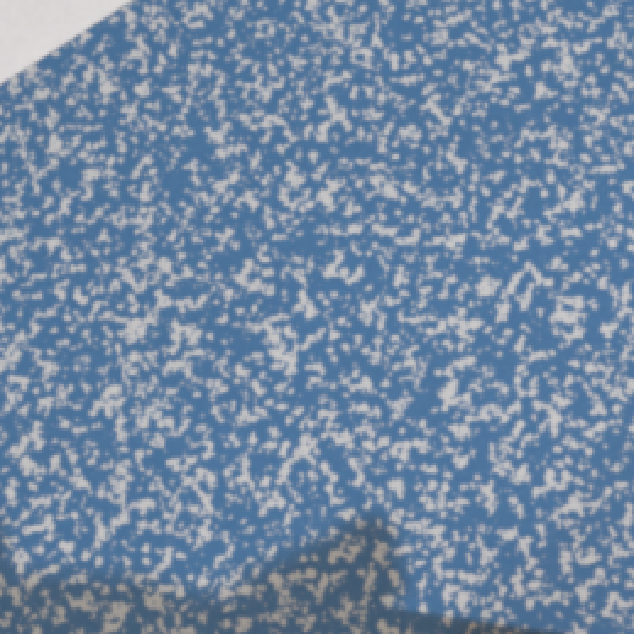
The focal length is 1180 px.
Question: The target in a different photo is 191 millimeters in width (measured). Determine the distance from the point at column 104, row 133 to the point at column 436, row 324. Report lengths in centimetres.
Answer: 11.7

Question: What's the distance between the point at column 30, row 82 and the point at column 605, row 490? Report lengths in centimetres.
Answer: 20.9

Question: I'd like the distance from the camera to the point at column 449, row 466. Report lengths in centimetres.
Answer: 30.4

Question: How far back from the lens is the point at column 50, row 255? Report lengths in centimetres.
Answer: 35

